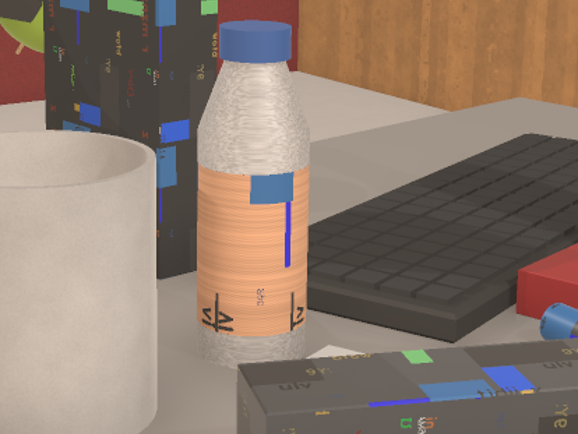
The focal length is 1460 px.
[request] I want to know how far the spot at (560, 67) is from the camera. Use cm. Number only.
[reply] 389.1
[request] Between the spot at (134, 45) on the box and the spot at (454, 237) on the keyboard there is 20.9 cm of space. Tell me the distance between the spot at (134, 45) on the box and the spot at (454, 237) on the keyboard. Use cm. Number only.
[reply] 20.9
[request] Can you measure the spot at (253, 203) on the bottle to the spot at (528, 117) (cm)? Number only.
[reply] 61.5
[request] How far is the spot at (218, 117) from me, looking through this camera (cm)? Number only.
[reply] 65.6
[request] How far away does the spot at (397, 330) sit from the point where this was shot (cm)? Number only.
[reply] 73.3
